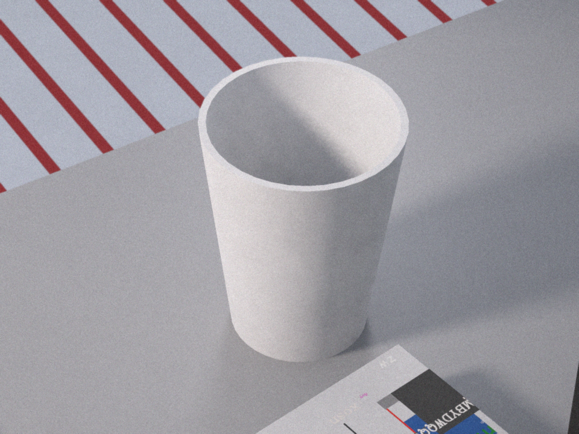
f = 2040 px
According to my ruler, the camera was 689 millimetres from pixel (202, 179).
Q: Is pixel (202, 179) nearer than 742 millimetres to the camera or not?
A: Yes.
